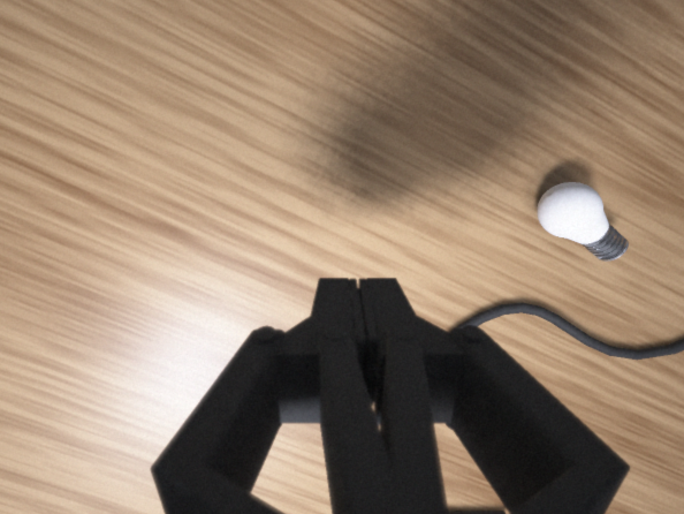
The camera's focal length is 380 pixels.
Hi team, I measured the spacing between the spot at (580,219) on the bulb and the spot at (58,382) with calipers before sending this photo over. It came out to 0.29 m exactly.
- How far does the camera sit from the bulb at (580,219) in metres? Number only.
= 0.198
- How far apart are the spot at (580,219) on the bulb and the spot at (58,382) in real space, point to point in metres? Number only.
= 0.29
